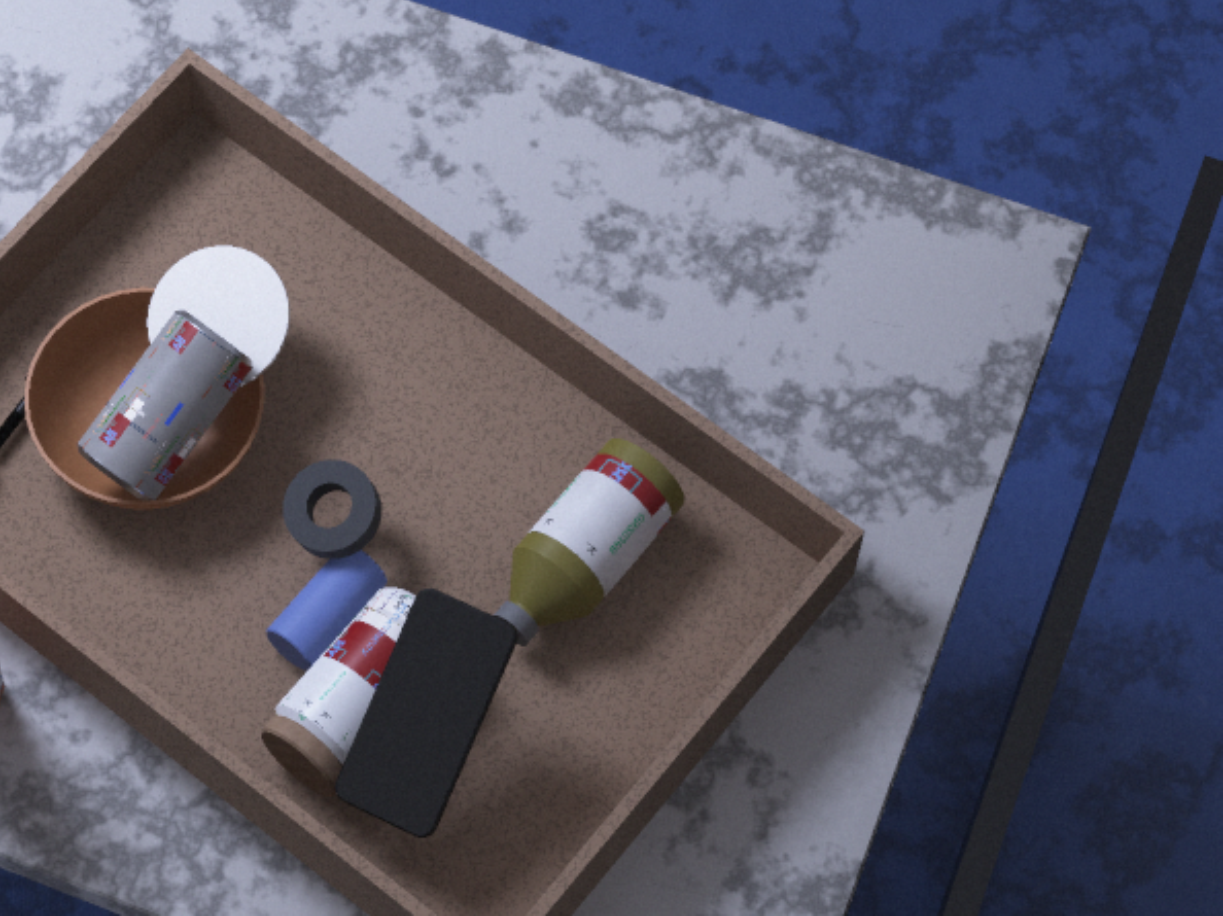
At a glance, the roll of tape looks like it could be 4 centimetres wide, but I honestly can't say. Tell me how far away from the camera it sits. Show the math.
True size ≈ 6.8 cm
Opposite edges: (298, 473), (366, 542)
Size in the image = √((366 - 298)² + (542 - 473)²) = 97 px
Focal length ≈ 3960 px
Distance from the camera = focal length × true size / size in the image = 3960 × 6.8 / 97 = 277.6 cm
